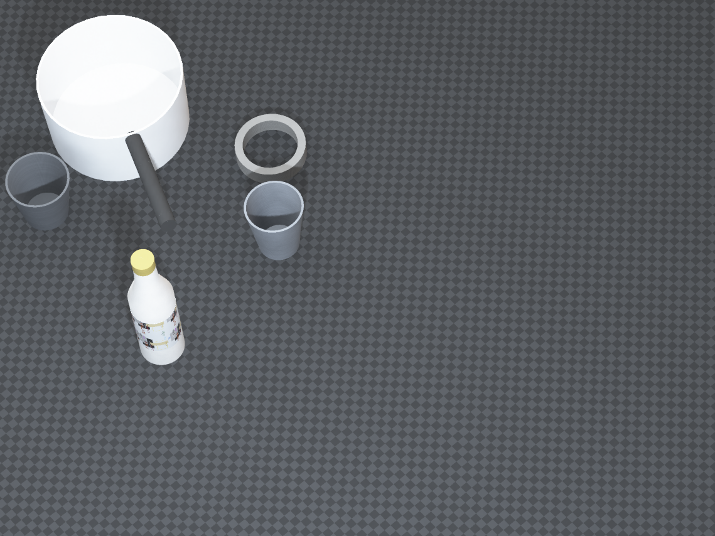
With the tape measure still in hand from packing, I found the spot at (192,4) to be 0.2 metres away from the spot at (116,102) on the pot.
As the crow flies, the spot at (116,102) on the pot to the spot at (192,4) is 0.2 metres.
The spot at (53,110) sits 4.23 metres from the camera.
